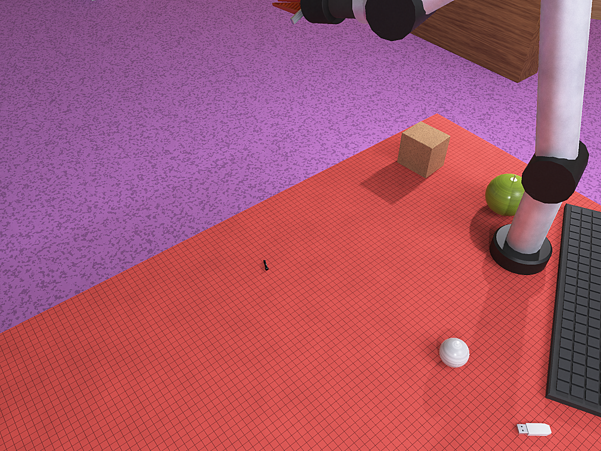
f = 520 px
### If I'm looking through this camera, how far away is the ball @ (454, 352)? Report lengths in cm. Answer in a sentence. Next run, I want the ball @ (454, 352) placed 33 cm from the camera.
The ball @ (454, 352) sits about 74.3 cm away.

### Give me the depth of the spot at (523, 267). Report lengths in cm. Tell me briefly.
Looks like 87.9 cm.

